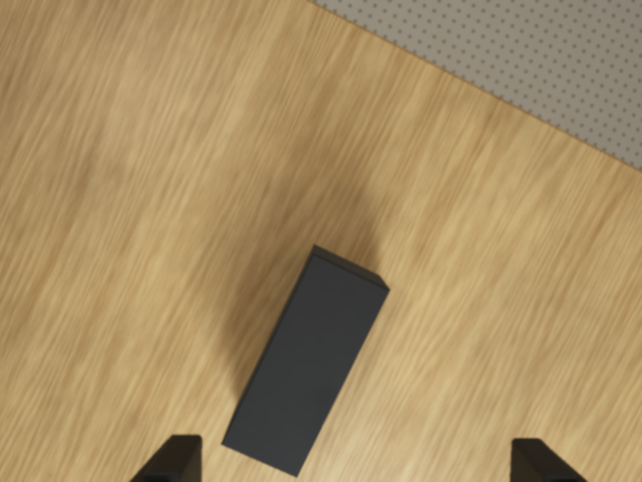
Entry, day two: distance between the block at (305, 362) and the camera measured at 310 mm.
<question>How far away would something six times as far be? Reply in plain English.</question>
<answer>It works out to 1860 mm.</answer>
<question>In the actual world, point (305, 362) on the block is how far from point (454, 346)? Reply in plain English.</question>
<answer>It comes to 124 mm.</answer>
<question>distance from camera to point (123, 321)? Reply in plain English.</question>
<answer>Depth: 367 mm.</answer>
